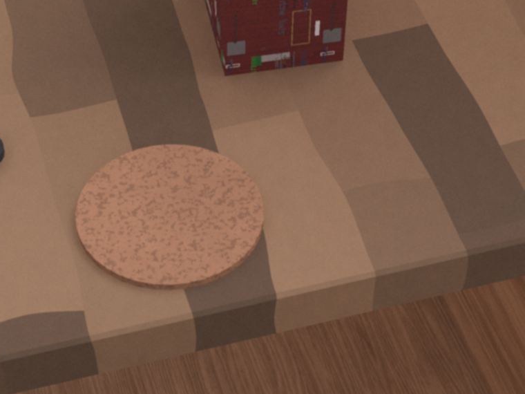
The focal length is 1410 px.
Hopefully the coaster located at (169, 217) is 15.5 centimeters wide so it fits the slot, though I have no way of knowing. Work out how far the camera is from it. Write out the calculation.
Real size ≈ 9.0 cm
Opposite edges: (75, 217), (262, 217)
Size in the image = 262 − 75 = 187 px
Depth = focal length × real size / size in the image = 1410 × 9.0 / 187 = 67.9 cm
